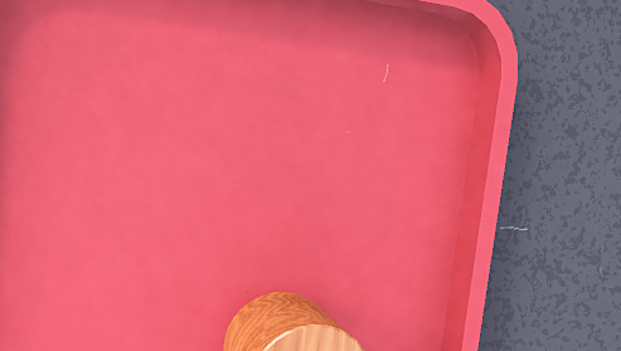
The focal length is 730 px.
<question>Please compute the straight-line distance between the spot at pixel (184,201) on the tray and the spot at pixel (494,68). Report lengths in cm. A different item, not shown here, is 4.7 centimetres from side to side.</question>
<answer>9.6</answer>
